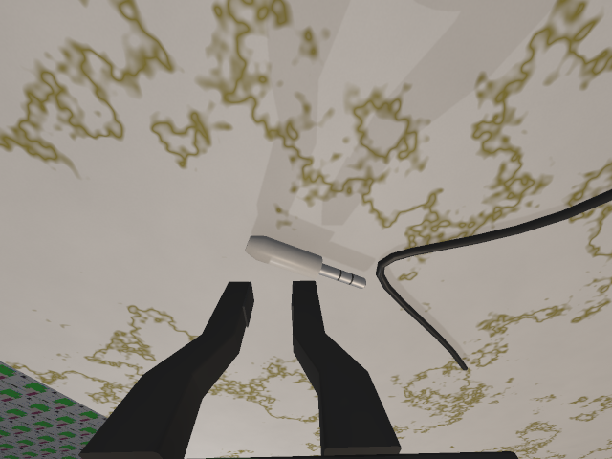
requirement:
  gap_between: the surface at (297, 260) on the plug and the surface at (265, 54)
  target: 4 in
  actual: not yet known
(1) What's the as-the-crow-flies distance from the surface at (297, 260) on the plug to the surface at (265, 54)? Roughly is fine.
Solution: Somewhere around 3 in.
